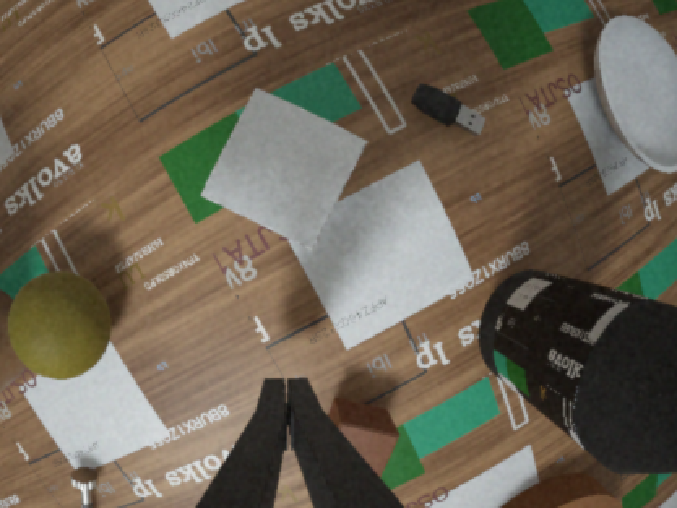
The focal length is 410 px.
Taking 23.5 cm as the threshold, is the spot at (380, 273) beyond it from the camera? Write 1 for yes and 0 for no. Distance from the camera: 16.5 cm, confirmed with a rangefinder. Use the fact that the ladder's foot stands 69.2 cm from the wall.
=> 0
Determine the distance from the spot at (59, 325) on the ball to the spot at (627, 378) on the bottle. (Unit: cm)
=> 17.3
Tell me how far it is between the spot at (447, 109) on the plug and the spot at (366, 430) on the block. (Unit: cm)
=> 12.7
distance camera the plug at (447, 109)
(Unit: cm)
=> 15.2
